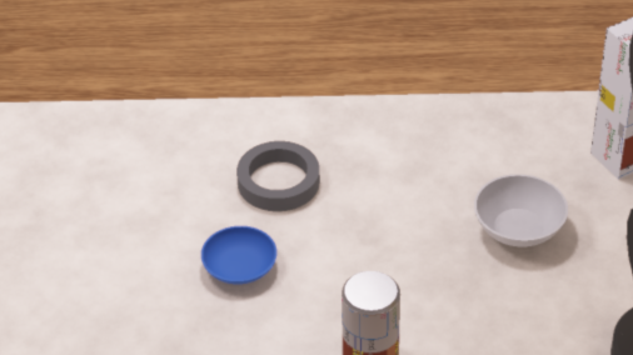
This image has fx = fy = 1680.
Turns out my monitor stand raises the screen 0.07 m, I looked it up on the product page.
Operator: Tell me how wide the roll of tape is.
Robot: The roll of tape: about 0.11 m.
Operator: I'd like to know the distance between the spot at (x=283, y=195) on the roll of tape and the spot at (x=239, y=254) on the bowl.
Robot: roughly 0.1 m
